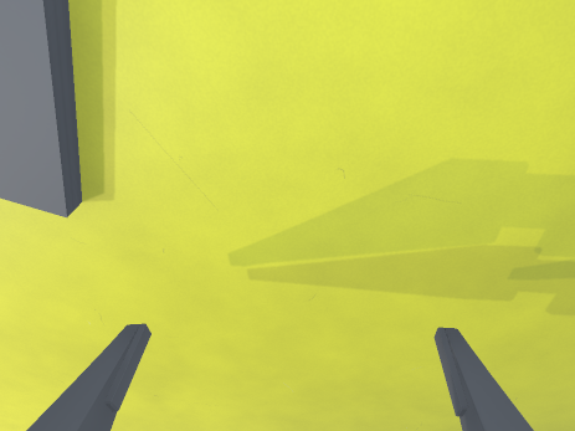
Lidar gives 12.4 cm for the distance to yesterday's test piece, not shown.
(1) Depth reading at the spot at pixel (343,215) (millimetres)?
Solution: 115mm
